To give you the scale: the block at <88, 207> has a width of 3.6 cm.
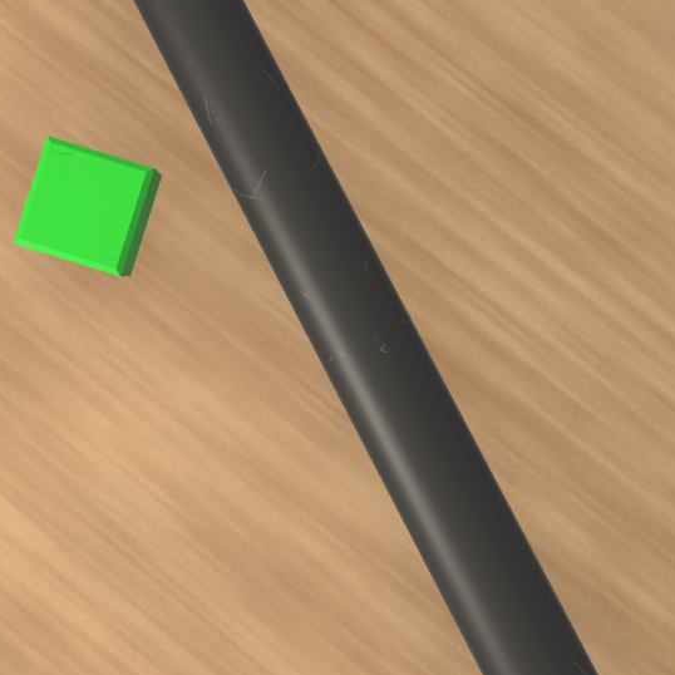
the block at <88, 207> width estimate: 3.6 cm
